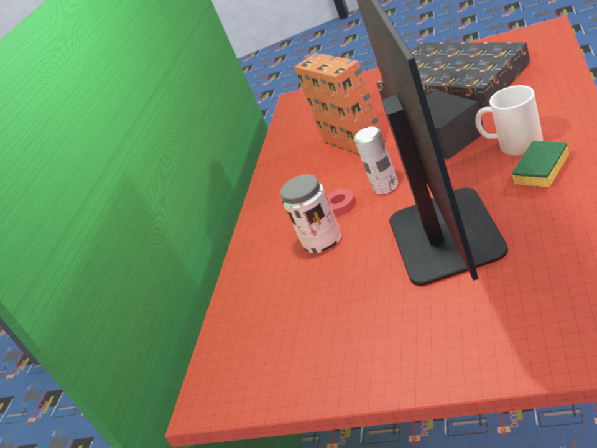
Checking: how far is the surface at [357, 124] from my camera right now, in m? ~1.5 meters
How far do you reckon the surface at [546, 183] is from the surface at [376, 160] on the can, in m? ~0.32 meters
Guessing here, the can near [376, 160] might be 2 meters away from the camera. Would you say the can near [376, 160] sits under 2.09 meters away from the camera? Yes
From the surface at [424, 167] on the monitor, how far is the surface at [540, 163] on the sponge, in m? ~0.3 meters
